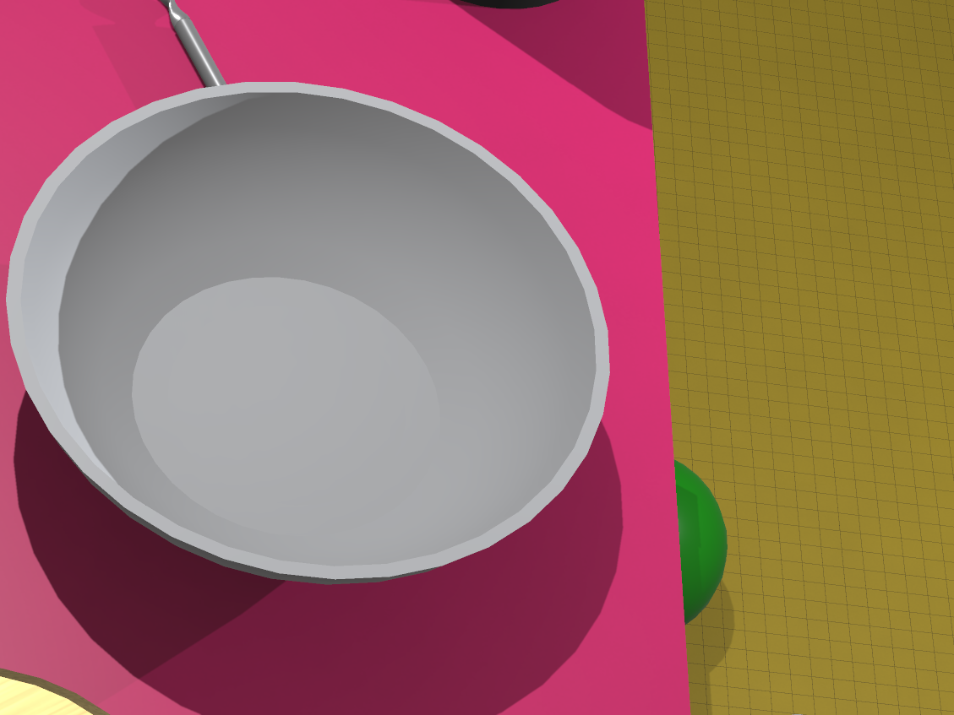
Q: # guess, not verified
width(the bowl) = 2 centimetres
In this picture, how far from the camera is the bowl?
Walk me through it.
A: Real size ≈ 12.8 cm
Opposite edges: (25, 216), (588, 450)
Size in pixels = sqrt((588 - 25)^2 + (450 - 216)^2) = 610 px
Focal length ≈ 2850 px
Depth = focal length * real size / size in pixels = 2850 * 12.8 / 610 = 59.8 cm
